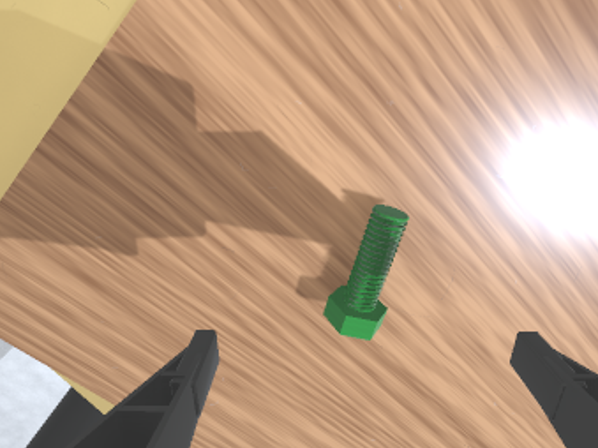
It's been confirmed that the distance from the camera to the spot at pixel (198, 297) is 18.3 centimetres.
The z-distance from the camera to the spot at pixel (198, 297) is 18.3 centimetres.
